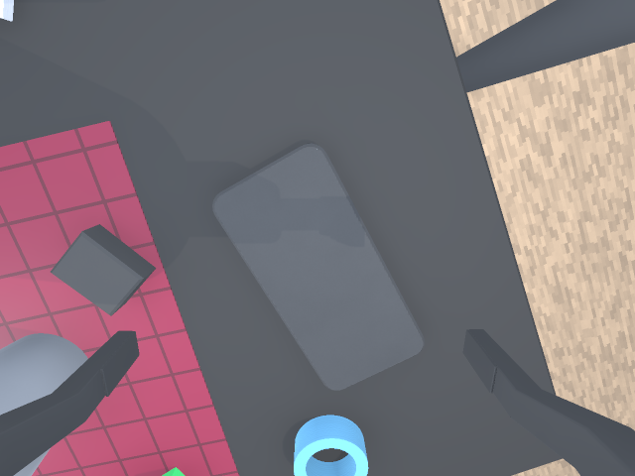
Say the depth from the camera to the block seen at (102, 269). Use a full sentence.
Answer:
Measured from the camera, the block seen at (102, 269) is 184 millimeters away.
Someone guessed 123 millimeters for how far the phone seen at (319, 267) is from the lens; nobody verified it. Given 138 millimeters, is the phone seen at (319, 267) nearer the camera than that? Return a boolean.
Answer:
False
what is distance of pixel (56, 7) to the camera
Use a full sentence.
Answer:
In camera coordinates, pixel (56, 7) has a depth of 168 millimeters.
